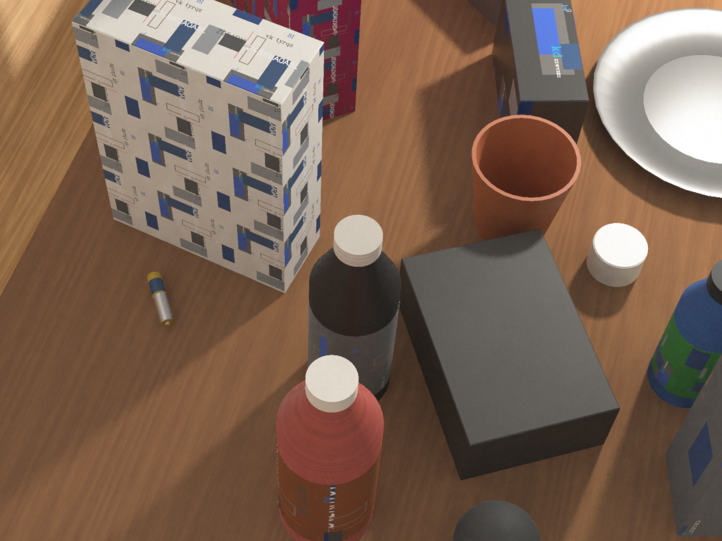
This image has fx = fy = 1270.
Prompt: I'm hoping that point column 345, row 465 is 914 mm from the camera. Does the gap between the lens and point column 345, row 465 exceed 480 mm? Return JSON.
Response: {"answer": true}

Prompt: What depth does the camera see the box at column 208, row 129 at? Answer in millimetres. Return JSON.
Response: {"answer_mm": 835}

